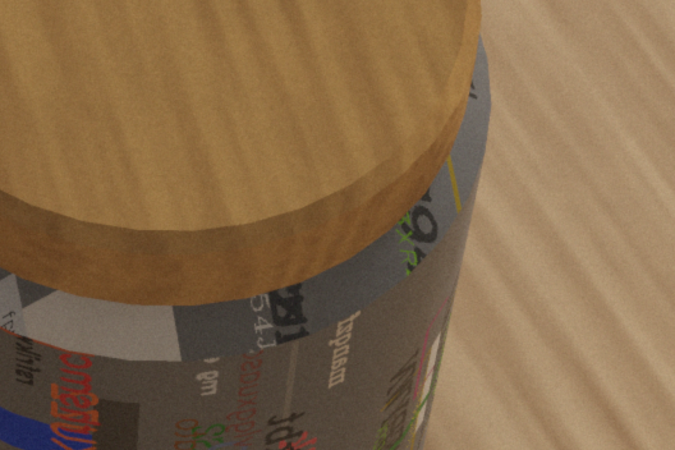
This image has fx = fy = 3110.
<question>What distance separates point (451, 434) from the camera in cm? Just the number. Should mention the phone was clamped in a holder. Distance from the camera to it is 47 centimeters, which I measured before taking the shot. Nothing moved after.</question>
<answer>47</answer>
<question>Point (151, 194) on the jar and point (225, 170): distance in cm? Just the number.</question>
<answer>0.9</answer>
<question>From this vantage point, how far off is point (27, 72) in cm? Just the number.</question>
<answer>37</answer>
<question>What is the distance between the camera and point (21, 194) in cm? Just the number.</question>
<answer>36</answer>
